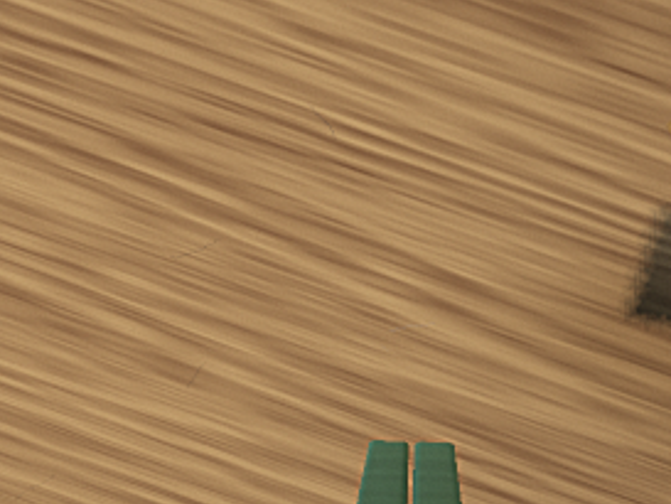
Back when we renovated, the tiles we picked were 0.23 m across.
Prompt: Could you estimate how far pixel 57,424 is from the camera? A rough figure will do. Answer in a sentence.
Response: The distance from the camera to pixel 57,424 is 0.25 m.

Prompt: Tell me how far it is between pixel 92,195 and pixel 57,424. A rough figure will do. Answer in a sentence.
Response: Measured point to point, pixel 92,195 and pixel 57,424 are 0.08 m apart.

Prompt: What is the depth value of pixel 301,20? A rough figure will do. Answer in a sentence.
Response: Pixel 301,20 is at a depth of 0.17 m.

